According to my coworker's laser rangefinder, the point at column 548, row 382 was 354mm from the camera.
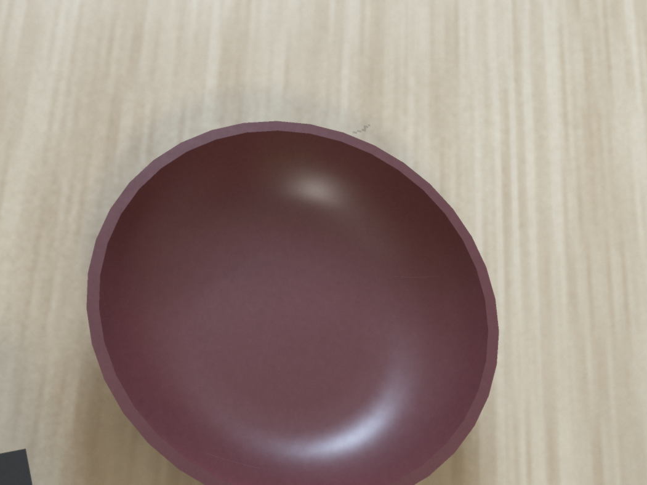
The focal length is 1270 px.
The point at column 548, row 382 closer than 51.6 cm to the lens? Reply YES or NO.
YES
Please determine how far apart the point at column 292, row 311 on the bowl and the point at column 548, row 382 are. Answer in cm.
7.6 cm
